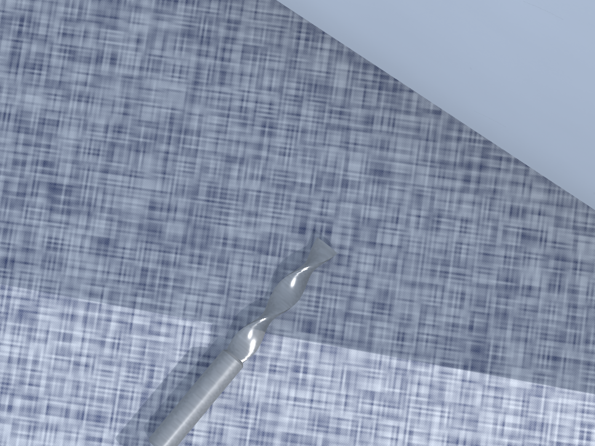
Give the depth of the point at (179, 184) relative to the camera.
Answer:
65.7 cm.
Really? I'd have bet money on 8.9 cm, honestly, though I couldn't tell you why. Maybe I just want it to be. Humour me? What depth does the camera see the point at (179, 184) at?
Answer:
65.7 cm.
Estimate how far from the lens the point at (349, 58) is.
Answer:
66.4 cm.
